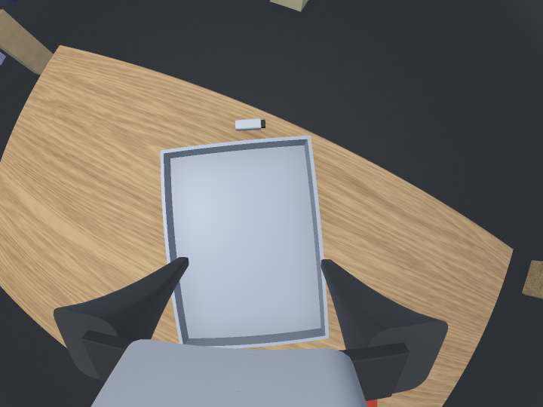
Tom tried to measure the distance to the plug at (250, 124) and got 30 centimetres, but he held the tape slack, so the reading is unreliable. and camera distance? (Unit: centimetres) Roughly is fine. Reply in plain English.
Roughly 38 centimetres from the viewpoint.

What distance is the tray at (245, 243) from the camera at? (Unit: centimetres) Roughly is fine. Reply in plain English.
38 centimetres, roughly.

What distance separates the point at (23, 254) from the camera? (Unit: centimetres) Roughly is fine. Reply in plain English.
Roughly 36 centimetres.

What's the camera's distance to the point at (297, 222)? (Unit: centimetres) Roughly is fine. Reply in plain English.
Maybe 38 centimetres.

